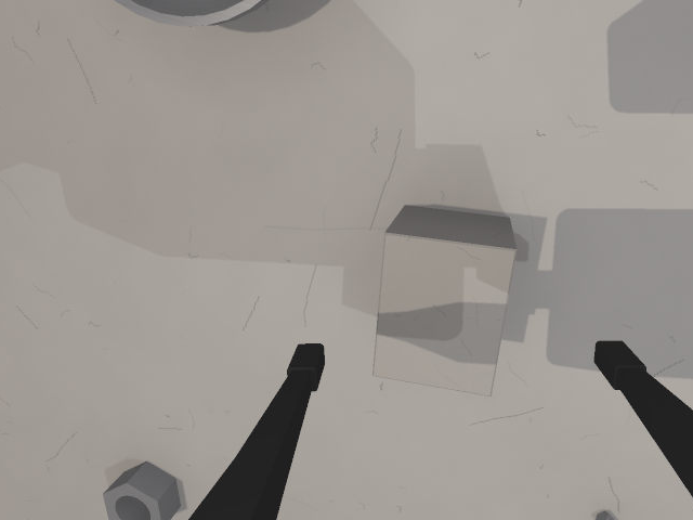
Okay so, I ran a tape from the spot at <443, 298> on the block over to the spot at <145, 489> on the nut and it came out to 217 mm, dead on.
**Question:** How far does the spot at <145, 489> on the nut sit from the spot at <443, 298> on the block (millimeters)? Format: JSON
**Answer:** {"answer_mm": 217}

